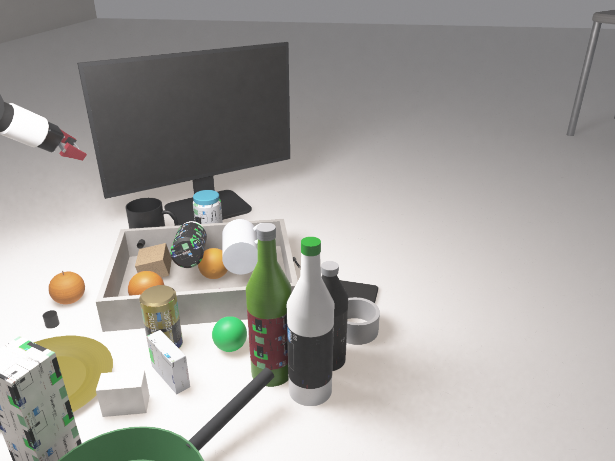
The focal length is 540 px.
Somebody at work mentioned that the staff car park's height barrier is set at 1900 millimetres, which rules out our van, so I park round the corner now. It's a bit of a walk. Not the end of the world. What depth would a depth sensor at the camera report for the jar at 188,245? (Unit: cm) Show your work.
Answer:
Real span ≈ 6.6 cm
Endpoints: (173, 240), (204, 248)
Span in pixels = √((204 − 173)² + (248 − 240)²) = 32 px
Depth = focal length × real span / span in pixels = 540 × 6.6 / 32 = 111.4 cm
